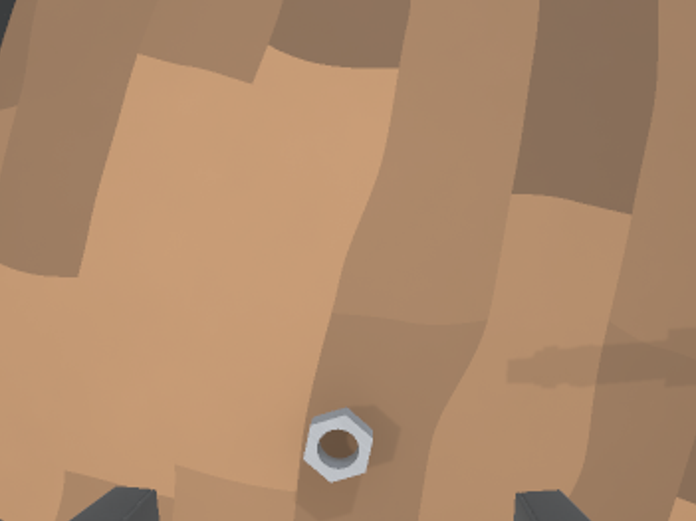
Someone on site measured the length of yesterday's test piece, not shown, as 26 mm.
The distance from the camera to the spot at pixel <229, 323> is 247 mm.
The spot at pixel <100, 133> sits 249 mm from the camera.
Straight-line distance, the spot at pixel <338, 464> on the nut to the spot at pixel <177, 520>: 82 mm.
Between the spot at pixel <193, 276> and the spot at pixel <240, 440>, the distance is 73 mm.
